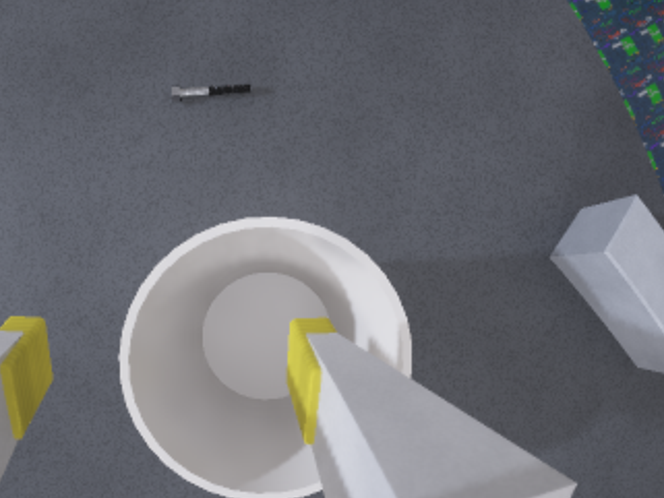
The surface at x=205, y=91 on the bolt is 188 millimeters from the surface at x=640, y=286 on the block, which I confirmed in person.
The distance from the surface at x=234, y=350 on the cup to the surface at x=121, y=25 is 149 millimeters.
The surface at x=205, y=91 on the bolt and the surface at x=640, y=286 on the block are 188 millimeters apart.
